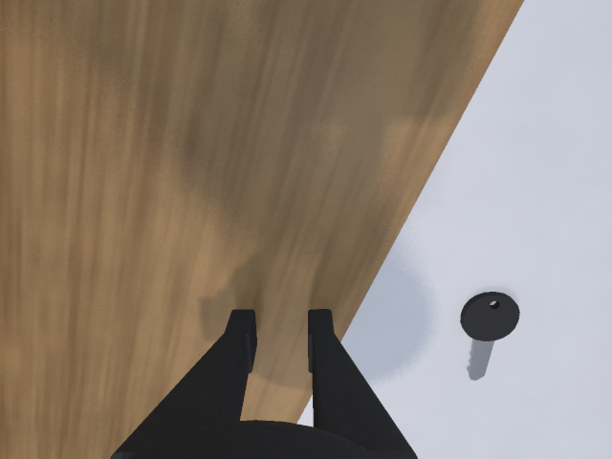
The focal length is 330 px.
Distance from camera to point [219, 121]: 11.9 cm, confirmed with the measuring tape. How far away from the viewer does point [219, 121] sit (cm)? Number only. 11.9
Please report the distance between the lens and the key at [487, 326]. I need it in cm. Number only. 14.2
